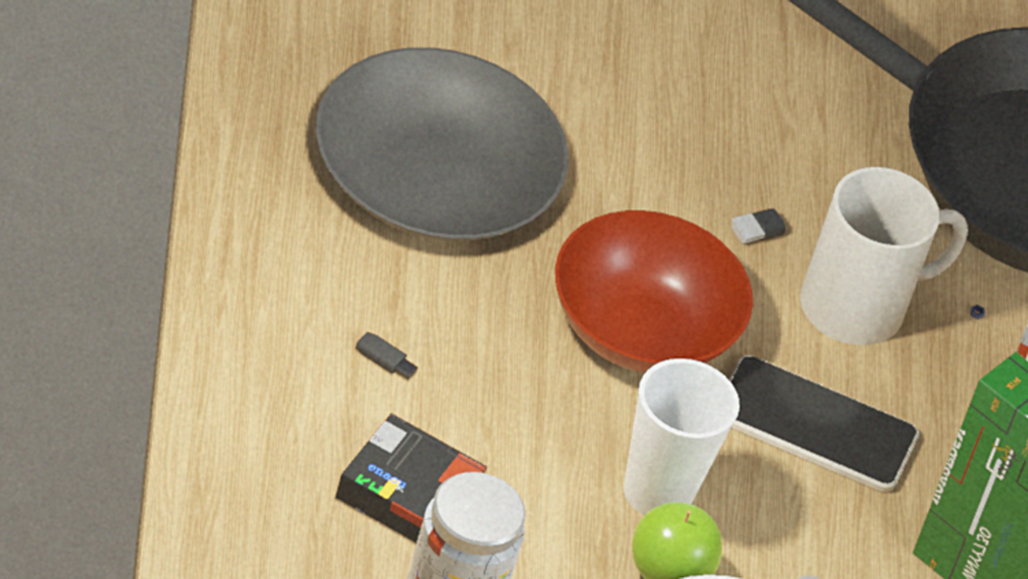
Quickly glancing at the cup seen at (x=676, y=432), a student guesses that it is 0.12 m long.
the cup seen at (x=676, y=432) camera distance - 4.29 m
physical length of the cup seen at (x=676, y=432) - 0.1 m
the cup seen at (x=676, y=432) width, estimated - 0.06 m
